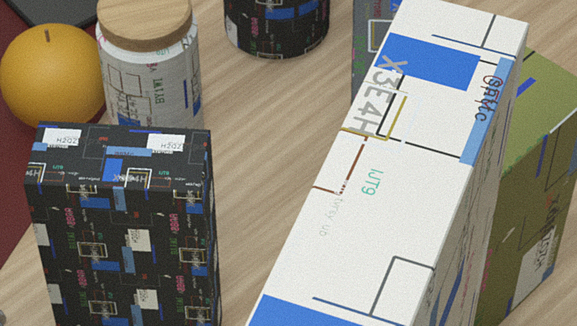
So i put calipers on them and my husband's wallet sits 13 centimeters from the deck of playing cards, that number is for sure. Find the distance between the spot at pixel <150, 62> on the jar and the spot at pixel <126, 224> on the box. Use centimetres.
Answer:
16.4
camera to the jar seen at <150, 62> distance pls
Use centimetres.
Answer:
83.2
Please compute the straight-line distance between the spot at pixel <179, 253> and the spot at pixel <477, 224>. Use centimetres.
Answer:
18.6
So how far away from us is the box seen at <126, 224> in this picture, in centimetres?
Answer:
69.7
